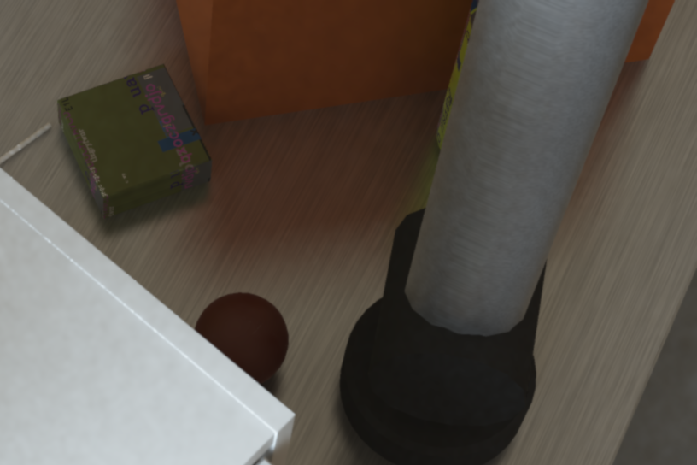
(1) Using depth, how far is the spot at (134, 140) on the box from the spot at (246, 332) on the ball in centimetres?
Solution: 16.5 centimeters
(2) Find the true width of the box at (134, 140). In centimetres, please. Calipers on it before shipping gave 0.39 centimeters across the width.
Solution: Roughly 7.7 centimeters. The 0.39 centimeters figure must have the wrong number or unit.
